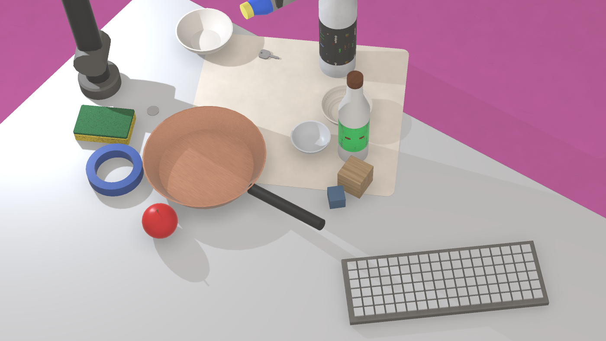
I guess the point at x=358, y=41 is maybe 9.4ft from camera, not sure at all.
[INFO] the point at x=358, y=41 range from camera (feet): 10.8
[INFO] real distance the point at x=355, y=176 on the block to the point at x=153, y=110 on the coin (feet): 1.5
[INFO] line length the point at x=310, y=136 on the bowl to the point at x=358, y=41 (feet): 3.8
